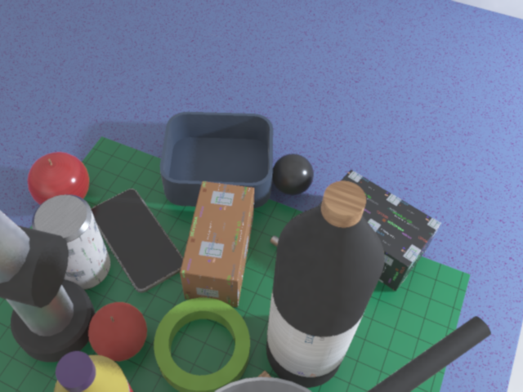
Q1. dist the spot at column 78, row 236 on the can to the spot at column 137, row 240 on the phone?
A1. 5.2 inches

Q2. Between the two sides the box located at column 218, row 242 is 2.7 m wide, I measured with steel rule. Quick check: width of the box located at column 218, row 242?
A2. 2.7 m can't be right. It looks like about 2.7 inches.

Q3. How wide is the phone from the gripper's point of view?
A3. 2.8 inches

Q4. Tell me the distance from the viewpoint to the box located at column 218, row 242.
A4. 26 inches

